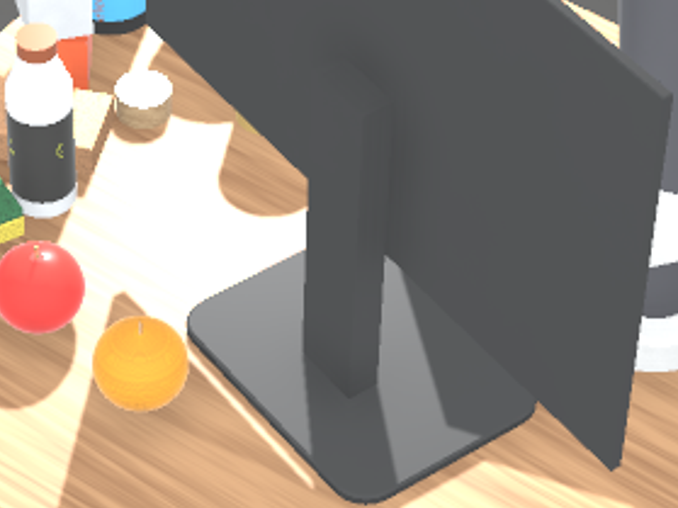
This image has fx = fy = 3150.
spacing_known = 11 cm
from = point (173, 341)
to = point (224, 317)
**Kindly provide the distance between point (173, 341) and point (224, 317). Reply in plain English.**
Straight line: 11 cm.

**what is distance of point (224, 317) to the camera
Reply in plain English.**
Depth: 286 cm.

